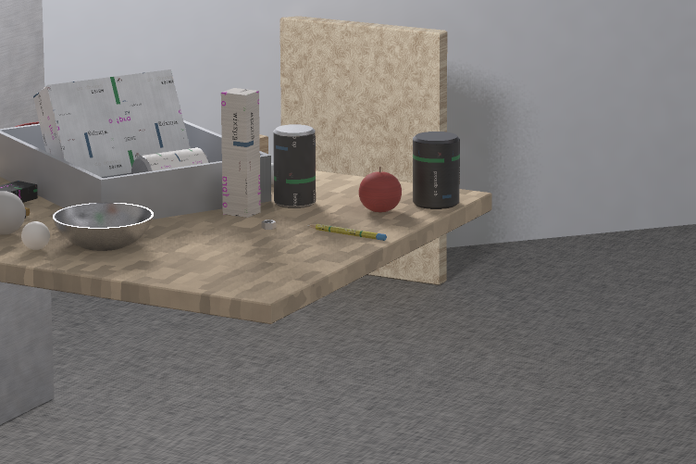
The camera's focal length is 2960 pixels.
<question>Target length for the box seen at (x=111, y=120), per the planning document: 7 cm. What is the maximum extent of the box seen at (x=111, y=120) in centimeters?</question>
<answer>23 cm</answer>
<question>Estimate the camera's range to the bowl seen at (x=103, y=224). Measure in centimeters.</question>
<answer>452 cm</answer>
